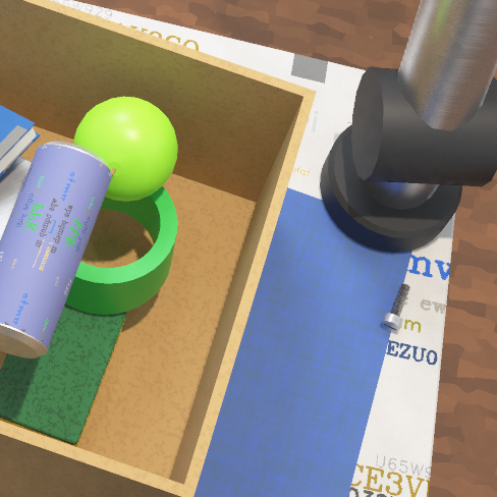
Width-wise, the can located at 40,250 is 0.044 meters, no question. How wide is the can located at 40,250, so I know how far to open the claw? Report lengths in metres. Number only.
0.044

